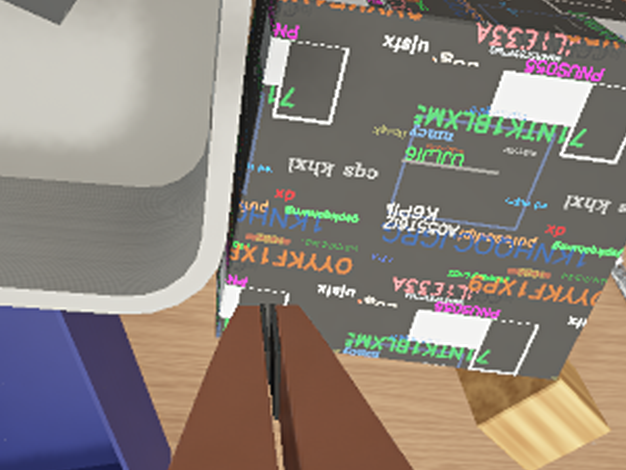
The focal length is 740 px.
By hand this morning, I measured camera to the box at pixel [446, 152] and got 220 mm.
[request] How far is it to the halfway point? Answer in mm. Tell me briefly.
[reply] That comes to 110 mm.
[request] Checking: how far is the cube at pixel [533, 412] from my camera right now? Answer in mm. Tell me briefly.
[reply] 339 mm.
